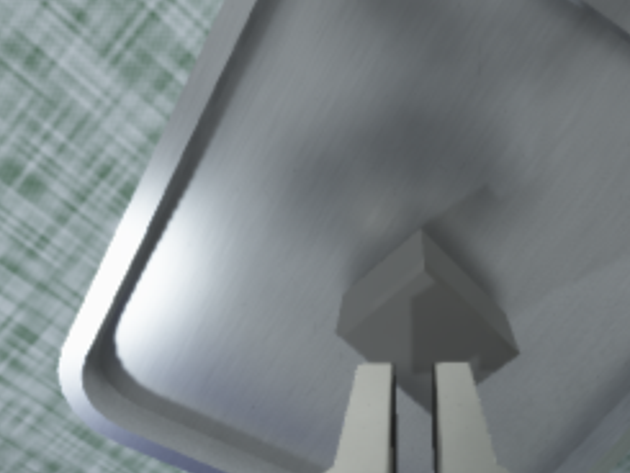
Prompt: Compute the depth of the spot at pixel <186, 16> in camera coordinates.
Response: Approximately 5.7 inches.

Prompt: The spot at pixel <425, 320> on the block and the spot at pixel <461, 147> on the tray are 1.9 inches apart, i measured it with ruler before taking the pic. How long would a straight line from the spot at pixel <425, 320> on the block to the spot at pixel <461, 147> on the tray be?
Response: According to the information above, 1.9 inches.

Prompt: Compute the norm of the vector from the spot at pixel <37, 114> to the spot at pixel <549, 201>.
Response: I get 5.7 inches.

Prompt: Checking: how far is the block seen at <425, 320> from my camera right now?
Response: The depth is 5.5 inches.

